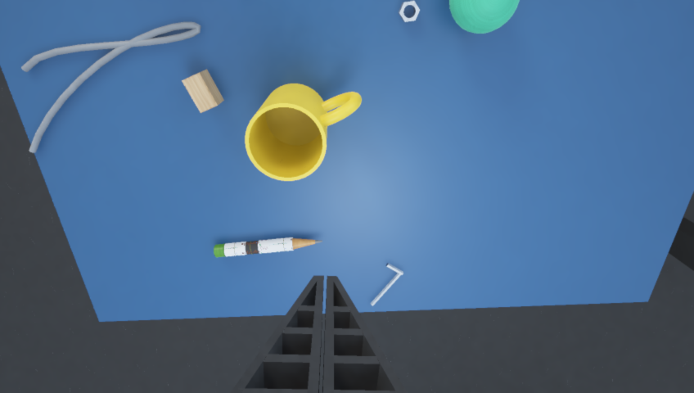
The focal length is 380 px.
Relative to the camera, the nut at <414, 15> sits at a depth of 34.7 cm.
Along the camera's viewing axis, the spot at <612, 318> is 171.6 cm out.
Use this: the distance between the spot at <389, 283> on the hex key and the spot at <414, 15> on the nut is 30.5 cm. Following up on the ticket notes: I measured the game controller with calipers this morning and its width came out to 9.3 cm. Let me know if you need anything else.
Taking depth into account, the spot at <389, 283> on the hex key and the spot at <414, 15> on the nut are 30.5 cm apart.
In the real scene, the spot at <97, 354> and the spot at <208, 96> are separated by 184.5 cm, point to point.
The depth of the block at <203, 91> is 35.3 cm.
